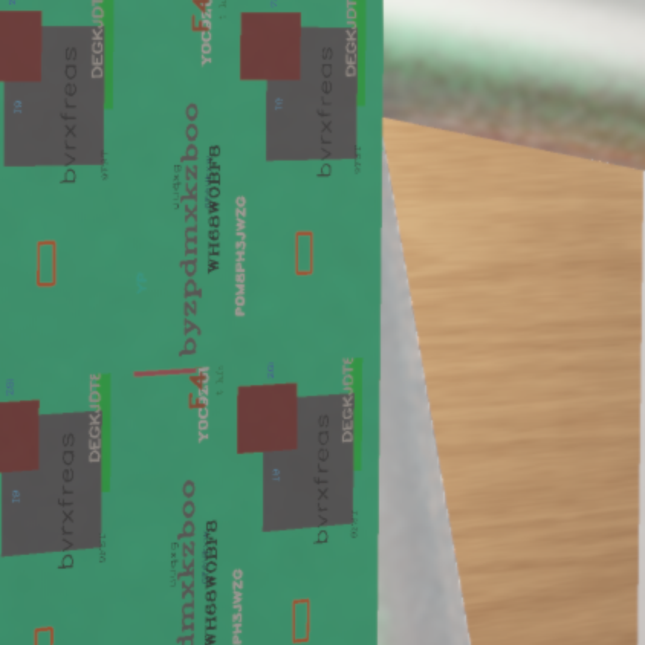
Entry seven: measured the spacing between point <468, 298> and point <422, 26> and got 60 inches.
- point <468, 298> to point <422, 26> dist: 60 inches
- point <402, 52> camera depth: 57.6 inches
